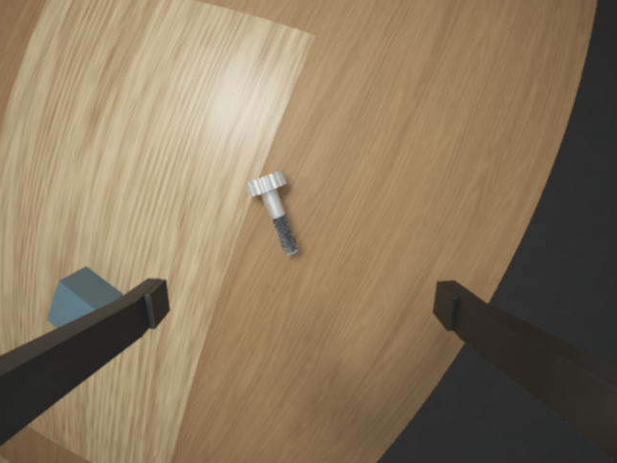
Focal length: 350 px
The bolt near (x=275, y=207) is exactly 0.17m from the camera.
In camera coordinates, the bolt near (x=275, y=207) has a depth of 0.17m.
